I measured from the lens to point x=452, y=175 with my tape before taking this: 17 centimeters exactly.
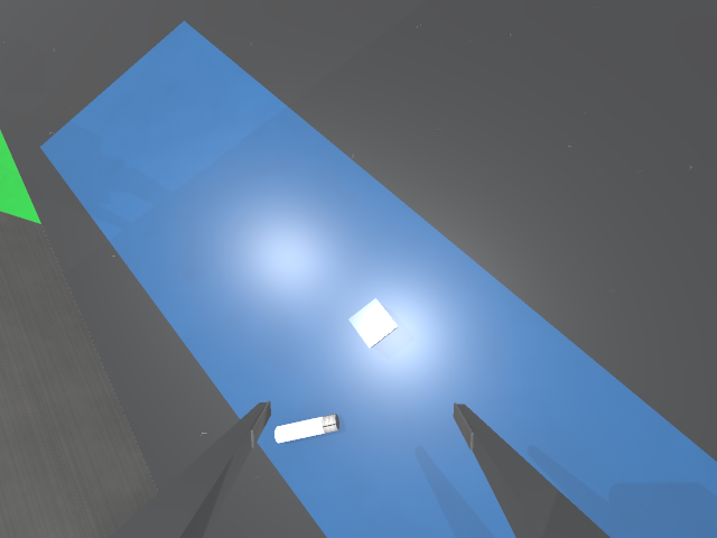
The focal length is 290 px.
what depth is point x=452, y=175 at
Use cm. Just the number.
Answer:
17
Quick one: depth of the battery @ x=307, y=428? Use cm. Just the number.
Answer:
14.2
